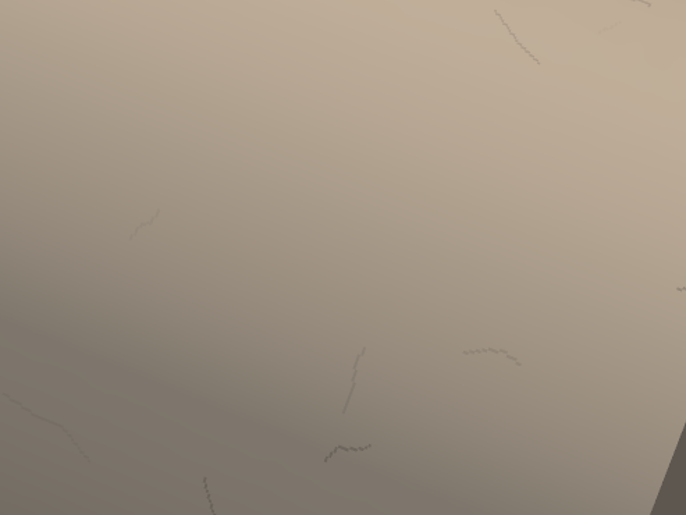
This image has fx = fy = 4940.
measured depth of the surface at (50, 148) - 17.2 inches
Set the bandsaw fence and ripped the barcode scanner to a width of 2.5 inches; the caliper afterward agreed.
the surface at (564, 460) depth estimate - 17 inches
